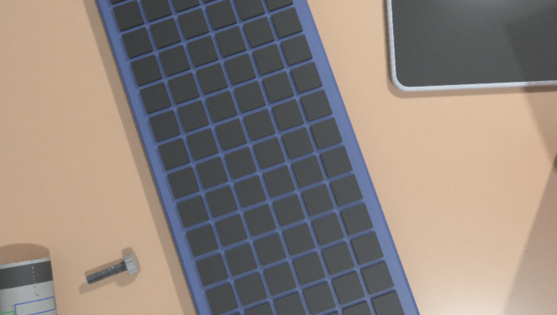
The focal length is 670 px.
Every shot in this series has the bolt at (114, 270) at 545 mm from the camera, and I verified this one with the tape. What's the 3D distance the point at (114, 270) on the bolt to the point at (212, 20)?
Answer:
220 mm
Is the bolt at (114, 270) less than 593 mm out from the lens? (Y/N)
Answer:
Y
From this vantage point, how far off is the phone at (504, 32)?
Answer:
559 mm
